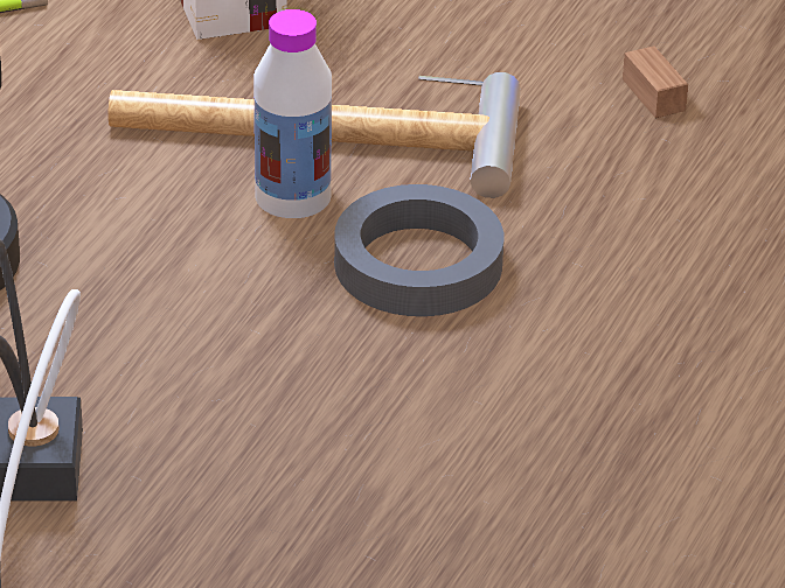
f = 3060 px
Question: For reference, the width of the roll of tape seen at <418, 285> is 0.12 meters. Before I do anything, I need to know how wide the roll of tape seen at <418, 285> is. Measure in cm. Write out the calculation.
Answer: Actual span ≈ 12.0 cm (your figure)
There's nothing to calculate: the width is 12.0 cm.
